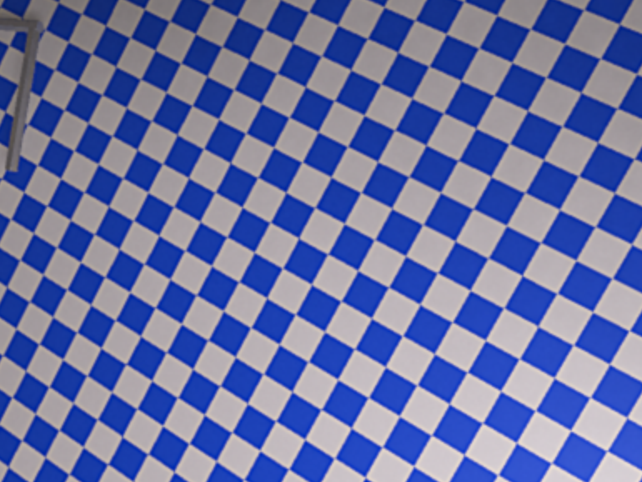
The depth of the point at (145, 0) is 32.2 cm.
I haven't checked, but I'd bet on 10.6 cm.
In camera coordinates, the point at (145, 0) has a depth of 32.2 cm.
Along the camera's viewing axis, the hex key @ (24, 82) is 32.7 cm out.
